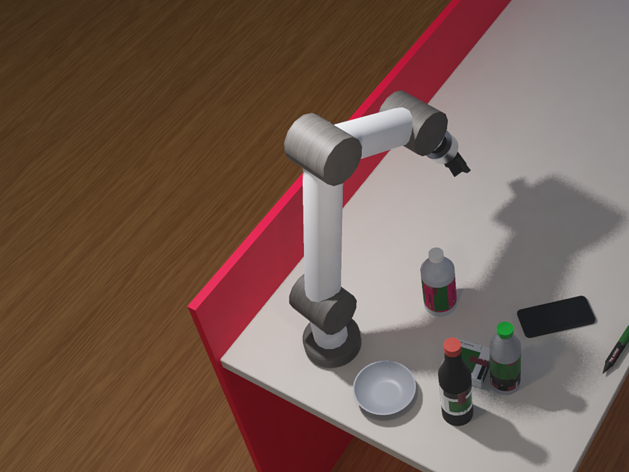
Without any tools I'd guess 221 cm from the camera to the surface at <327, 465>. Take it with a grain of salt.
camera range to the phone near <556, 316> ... 194 cm
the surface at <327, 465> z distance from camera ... 271 cm
